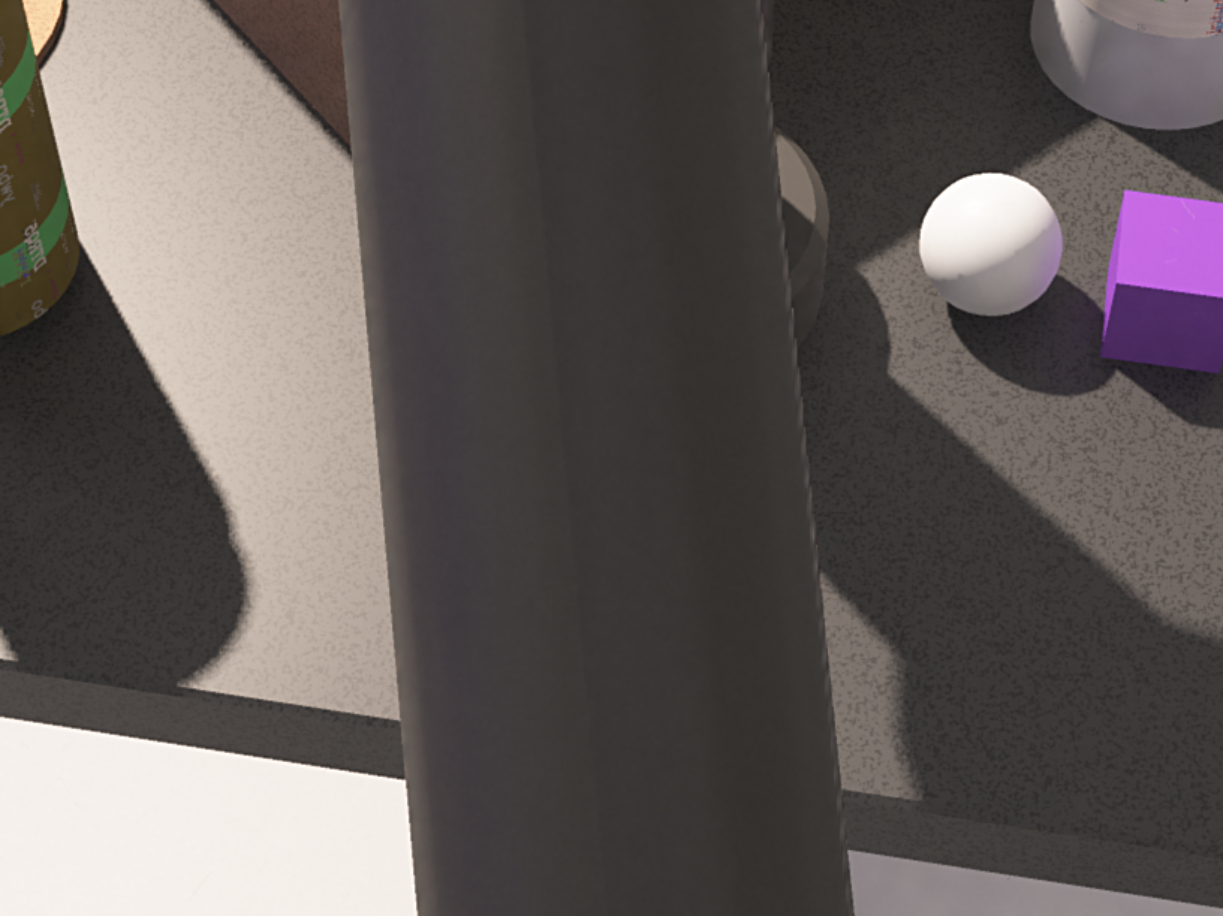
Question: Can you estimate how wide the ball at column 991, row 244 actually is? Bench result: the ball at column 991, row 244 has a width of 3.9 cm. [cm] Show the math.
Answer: Actual size = 3.9 cm (your figure)
There's nothing to calculate: the width is 3.9 cm.
